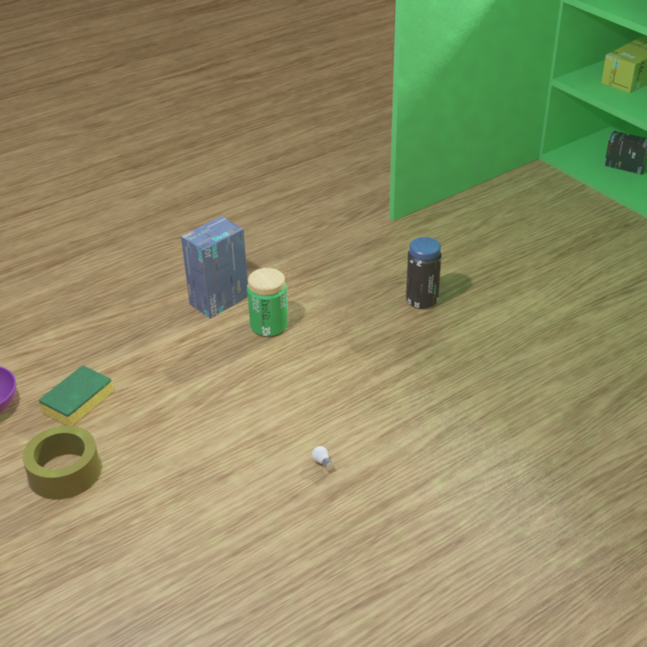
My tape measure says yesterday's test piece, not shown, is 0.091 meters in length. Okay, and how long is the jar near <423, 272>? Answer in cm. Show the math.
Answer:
Depth ≈ 179.6 cm
Edge pixels: (422, 308), (425, 237)
Apparent size = sqrt((425 - 422)^2 + (308 - 237)^2) = 71 px
Focal length ≈ 990 px
True size = depth * apparent size / focal length = 179.6 * 71 / 990 = 12.9 cm
